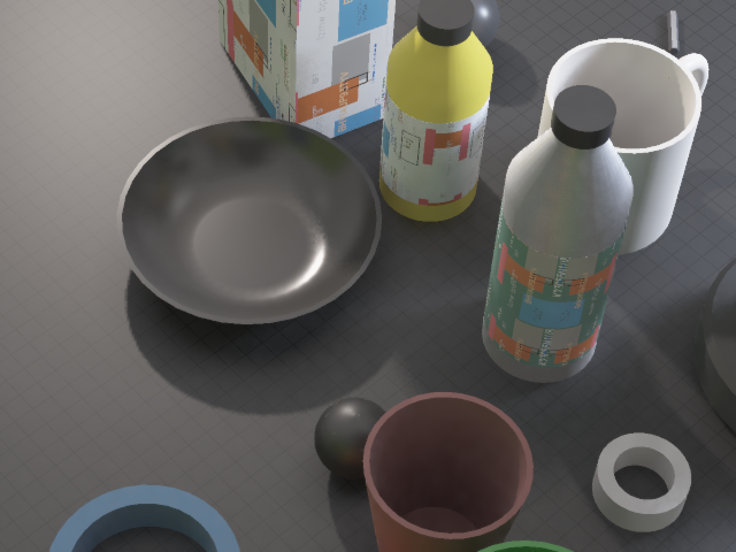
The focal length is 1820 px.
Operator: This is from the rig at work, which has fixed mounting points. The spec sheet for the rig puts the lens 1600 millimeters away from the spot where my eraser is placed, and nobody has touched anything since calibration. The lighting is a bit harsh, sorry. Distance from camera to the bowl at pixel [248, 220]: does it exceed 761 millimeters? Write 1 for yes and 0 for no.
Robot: 1
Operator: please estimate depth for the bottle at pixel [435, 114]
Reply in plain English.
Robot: In camera coordinates, the bottle at pixel [435, 114] has a depth of 998 millimeters.
